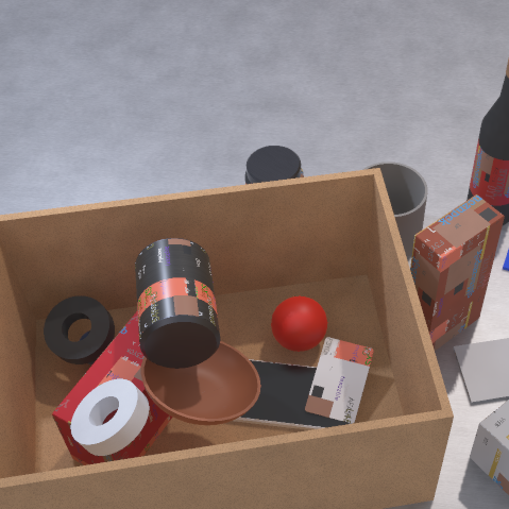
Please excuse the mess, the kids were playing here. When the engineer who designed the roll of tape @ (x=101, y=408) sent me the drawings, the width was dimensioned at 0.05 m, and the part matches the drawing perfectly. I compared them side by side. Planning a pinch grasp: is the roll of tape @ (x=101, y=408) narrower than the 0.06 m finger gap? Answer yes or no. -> Yes.
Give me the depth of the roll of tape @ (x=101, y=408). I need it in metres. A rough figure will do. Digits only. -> 0.61
